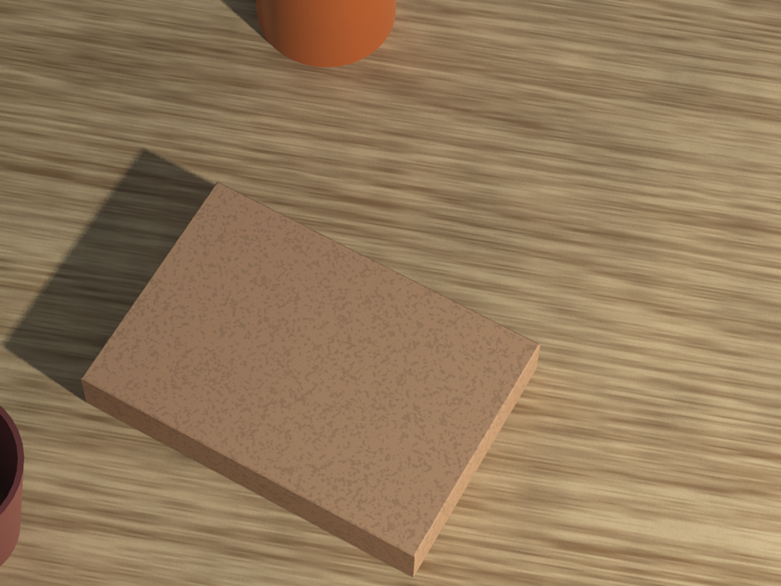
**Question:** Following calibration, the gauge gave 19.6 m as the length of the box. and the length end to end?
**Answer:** That 19.6 m doesn't fit this picture. I'd estimate 19.6 cm.

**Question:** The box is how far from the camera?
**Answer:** Roughly 115.4 cm

